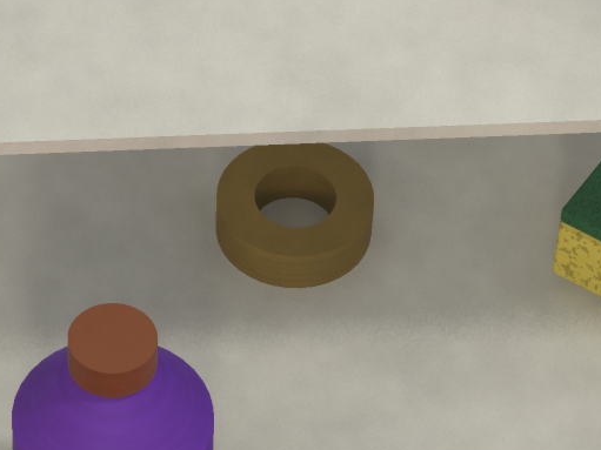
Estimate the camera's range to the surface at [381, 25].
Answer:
110.5 cm
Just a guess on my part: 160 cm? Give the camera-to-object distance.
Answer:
110.5 cm
